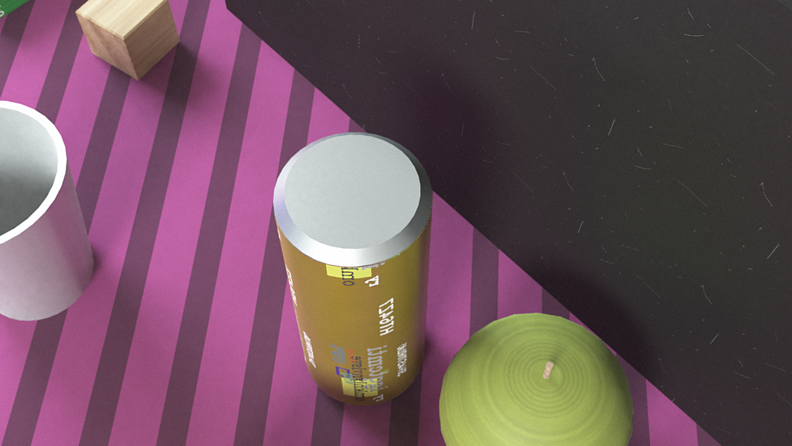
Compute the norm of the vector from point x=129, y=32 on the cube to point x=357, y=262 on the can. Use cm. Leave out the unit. 24
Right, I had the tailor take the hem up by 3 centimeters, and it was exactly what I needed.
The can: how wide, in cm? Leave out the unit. 5
